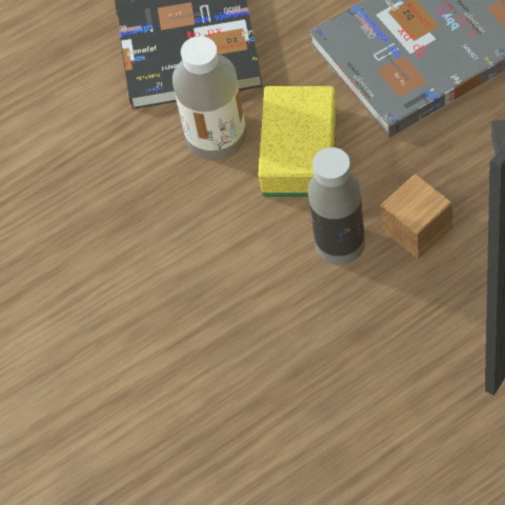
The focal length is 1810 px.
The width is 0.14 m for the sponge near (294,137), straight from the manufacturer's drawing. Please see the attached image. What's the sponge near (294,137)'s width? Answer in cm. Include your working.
True size = 14.0 cm (your figure)
Answer: 14.0 cm
